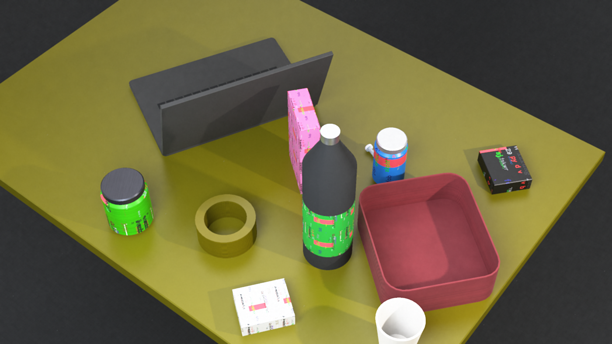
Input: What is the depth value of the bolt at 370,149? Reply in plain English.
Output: Somewhere near 1.75 meters.
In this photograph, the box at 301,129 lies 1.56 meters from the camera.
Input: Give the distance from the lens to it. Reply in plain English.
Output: That's 1.56 meters.
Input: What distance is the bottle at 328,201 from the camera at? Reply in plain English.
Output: That's 1.43 meters.
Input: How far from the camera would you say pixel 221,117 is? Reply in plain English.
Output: That's 1.7 meters.
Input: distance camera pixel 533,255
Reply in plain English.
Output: Depth: 2.33 meters.
